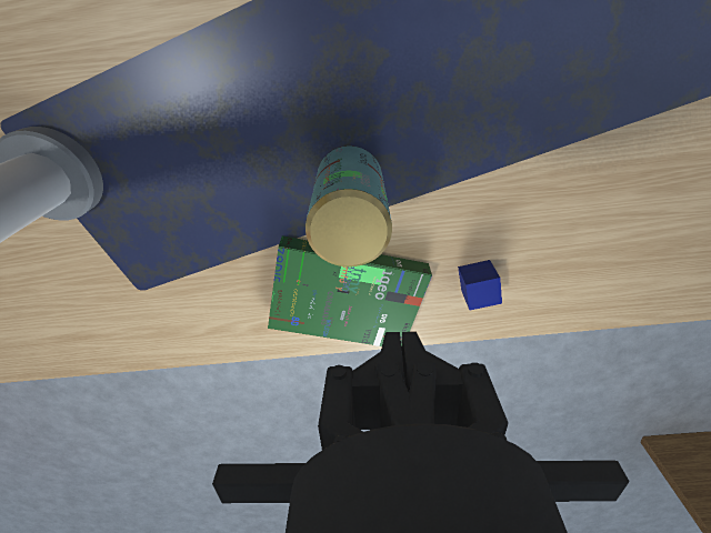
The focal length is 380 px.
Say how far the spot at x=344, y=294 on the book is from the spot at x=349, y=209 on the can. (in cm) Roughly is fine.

18

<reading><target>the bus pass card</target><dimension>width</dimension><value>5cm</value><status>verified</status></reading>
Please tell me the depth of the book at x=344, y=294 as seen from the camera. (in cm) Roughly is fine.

44

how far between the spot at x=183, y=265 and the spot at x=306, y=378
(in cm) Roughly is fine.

114

